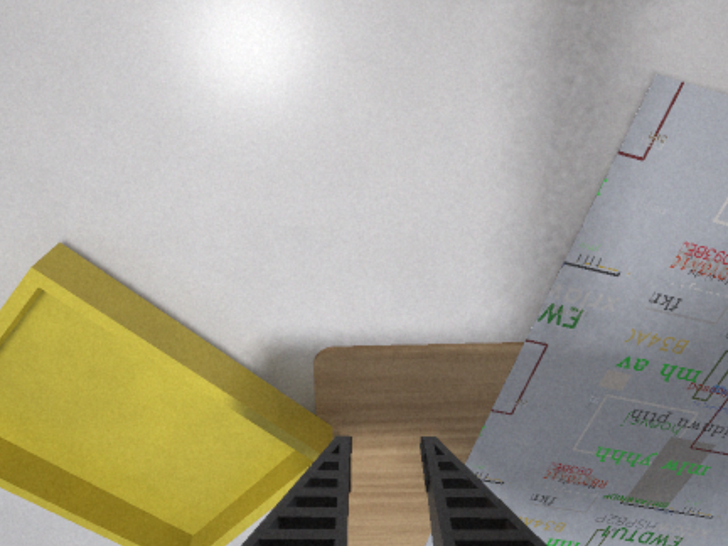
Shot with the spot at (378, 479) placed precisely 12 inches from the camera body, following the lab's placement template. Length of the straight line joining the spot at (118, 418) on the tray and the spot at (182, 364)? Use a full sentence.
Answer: Measured in 3D, the distance from the spot at (118, 418) on the tray to the spot at (182, 364) is 2.8 inches.
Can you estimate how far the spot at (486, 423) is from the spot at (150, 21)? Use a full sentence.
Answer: The Euclidean distance from the spot at (150, 21) to the spot at (486, 423) measures 9.5 inches.
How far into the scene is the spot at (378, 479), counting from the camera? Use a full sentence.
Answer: Measured from the camera, the spot at (378, 479) is 12 inches away.
